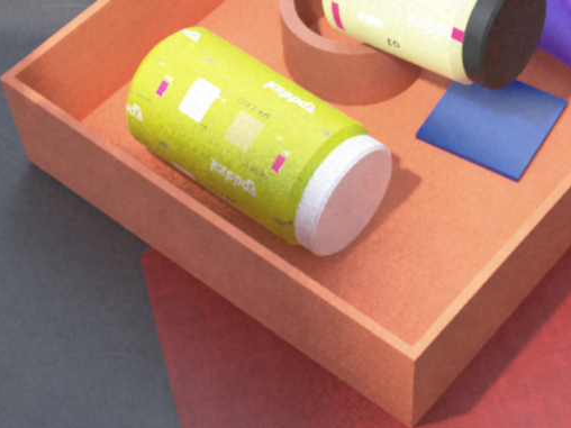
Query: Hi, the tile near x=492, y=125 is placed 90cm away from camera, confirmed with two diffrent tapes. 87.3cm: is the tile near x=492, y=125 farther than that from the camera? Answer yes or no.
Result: yes
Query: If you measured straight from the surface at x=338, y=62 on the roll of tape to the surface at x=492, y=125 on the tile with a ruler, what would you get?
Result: 11.3cm
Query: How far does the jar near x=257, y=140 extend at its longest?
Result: 17.2cm
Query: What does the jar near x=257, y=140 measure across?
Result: 8.4cm
